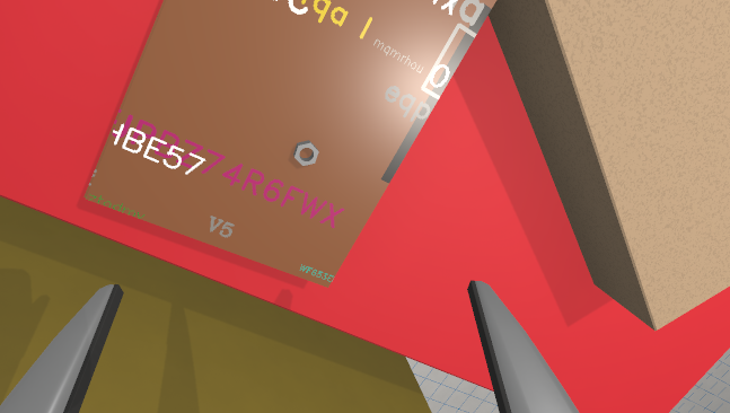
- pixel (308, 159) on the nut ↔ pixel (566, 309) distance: 217 mm
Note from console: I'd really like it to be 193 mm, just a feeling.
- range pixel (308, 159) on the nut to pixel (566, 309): 217 mm
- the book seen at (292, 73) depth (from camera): 184 mm
